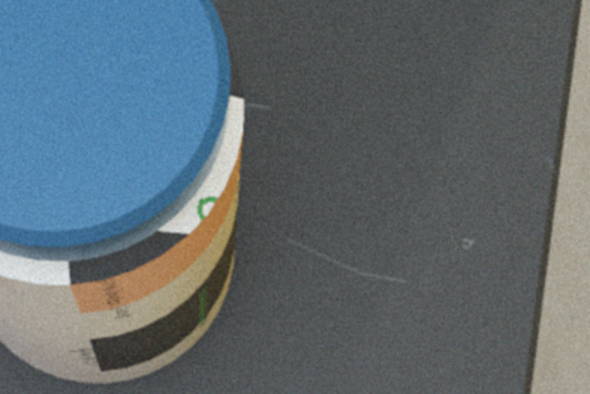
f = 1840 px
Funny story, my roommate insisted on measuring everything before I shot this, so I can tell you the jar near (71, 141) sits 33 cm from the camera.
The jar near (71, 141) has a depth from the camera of 33 cm.
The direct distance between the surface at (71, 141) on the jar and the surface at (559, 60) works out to 21 cm.
